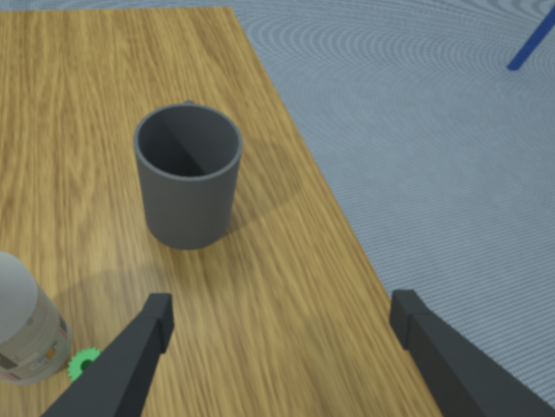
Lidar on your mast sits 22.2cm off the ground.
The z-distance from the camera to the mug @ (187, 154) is 34.3cm.
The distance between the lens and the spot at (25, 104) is 39.5cm.
